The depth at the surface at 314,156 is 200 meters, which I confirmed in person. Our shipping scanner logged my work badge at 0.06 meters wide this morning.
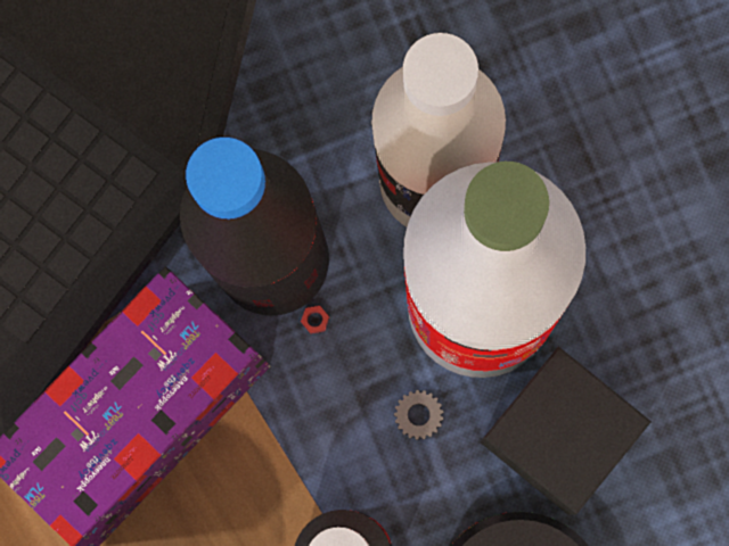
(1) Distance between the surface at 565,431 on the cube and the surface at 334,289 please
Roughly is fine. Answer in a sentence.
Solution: The distance is about 0.15 meters.
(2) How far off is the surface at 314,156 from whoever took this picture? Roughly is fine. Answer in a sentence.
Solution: About 0.95 meters, going by the photo. Is 200 meters a typo?
